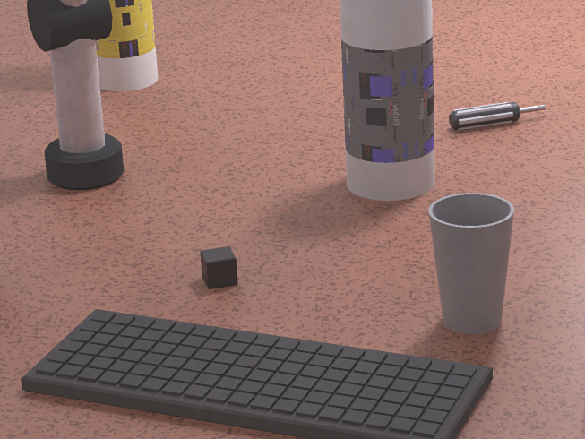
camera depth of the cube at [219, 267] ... 1.69 m
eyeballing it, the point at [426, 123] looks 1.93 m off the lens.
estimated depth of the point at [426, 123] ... 1.85 m
